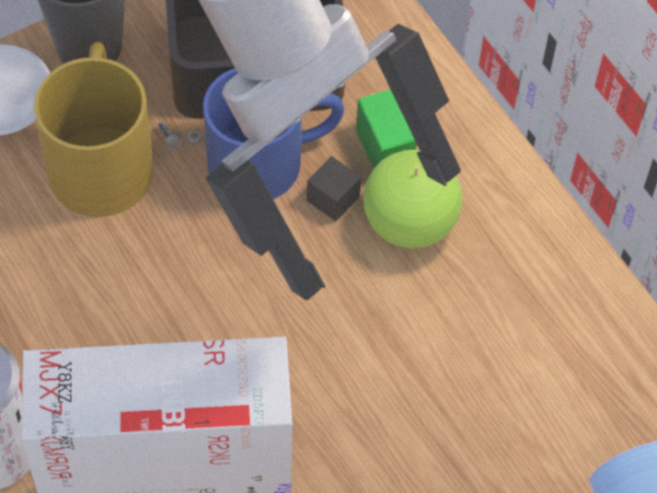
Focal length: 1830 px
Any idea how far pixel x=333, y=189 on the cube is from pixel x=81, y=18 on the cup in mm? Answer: 235 mm
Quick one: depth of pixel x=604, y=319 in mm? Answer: 1383 mm
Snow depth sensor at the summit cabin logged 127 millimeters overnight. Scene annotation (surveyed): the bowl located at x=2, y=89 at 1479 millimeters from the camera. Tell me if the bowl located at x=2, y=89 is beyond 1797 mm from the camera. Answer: no
